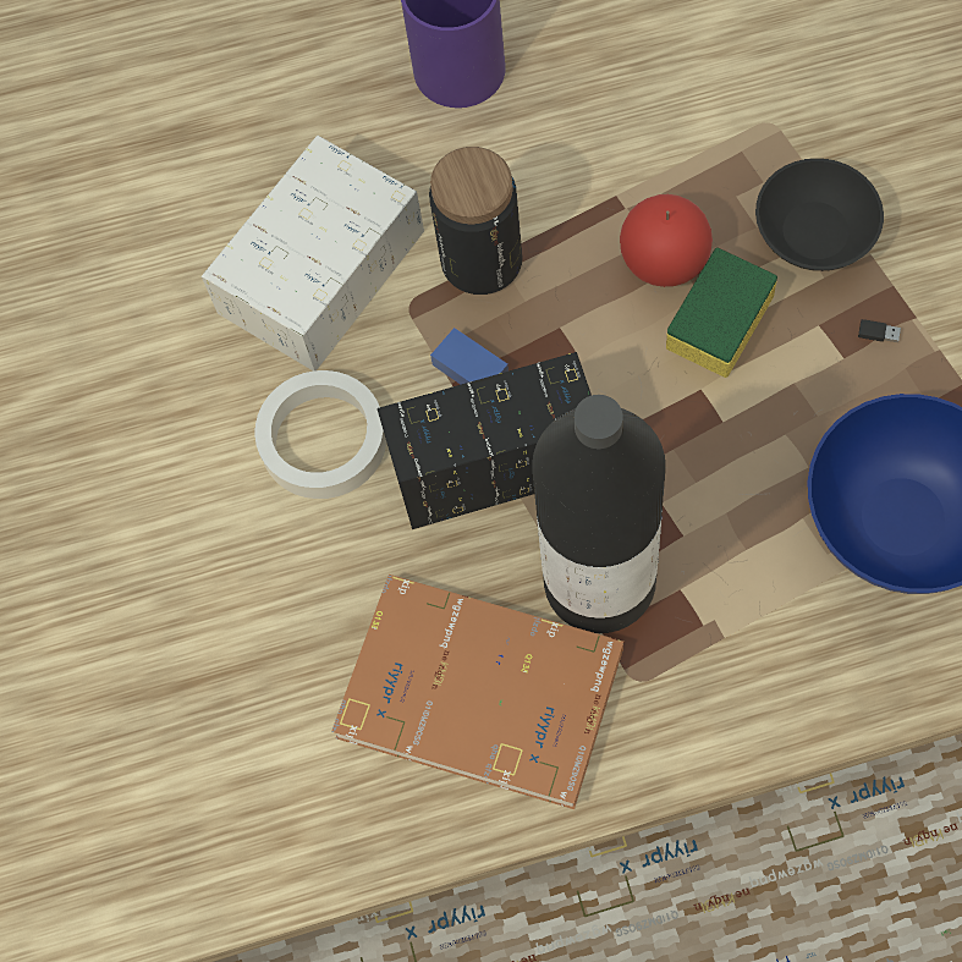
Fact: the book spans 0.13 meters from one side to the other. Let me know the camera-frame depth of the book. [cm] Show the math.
Physical size = 13.0 cm (as stated)
Opposite edges: (452, 773), (502, 607)
Size in pixels = sqrt((502 - 452)^2 + (773 - 607)^2) = 173 px
Focal length: about 1760 px
Depth = focal length * physical size / size in pixels = 1760 * 13.0 / 173 = 132.3 cm
